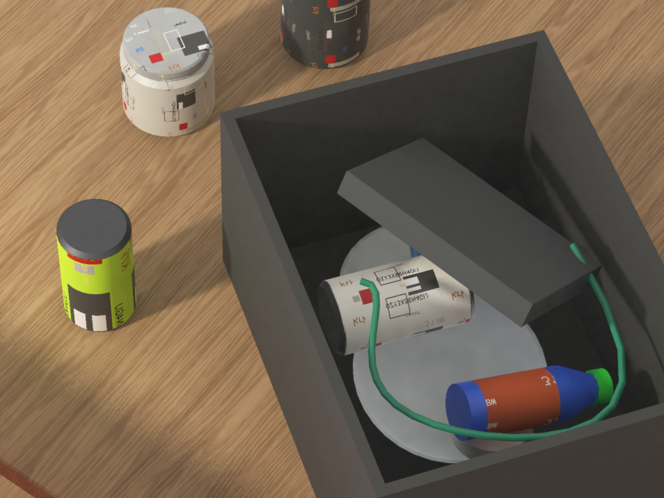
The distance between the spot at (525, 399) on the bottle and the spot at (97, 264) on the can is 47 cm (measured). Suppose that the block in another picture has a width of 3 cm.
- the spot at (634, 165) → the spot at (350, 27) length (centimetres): 36
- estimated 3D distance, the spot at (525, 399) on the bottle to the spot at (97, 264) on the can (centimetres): 47
